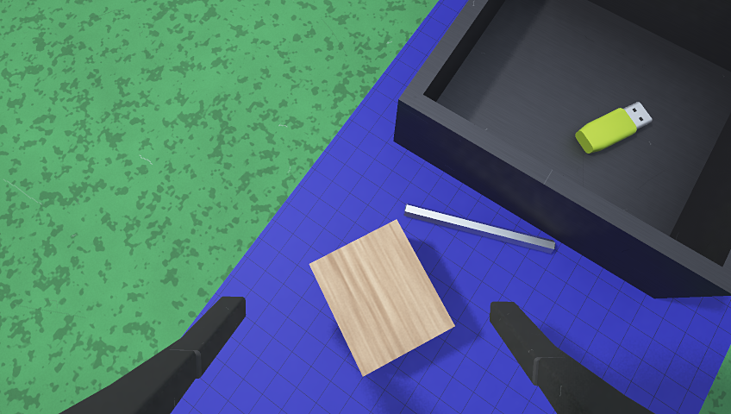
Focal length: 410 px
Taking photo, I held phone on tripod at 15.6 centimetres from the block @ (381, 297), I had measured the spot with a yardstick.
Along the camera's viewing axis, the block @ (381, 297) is 15.6 centimetres out.
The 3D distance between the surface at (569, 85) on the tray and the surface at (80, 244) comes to 26 centimetres.
